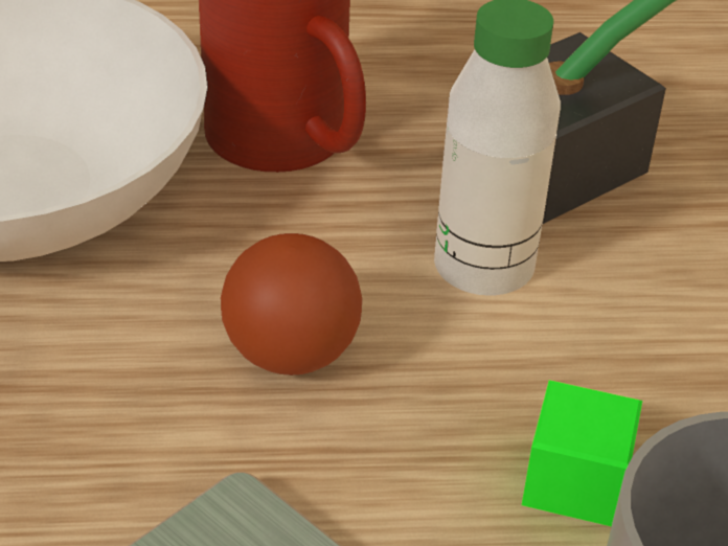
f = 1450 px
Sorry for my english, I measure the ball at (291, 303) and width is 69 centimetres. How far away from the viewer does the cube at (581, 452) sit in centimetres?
About 51.7 centimetres.
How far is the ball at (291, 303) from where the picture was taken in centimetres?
The depth is 55.1 centimetres.
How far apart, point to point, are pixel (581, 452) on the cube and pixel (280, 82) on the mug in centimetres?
The distance is about 23.6 centimetres.
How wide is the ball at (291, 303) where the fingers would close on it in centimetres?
It looks closer to 5.5 centimetres, so I'd double-check that 69 centimetres.
